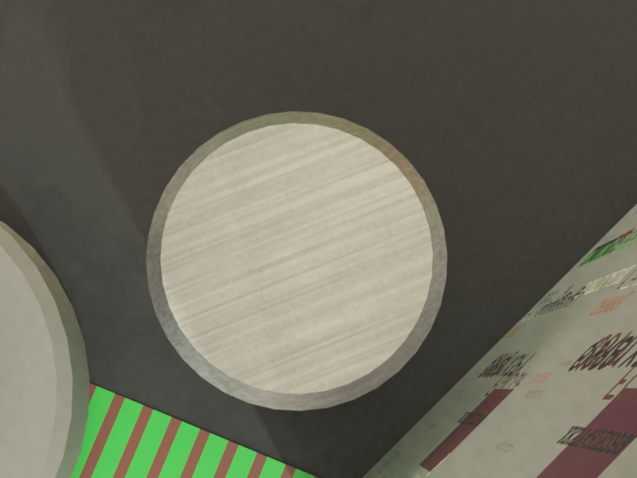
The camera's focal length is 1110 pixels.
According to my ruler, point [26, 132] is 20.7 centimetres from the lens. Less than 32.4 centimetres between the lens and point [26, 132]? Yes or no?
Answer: Yes
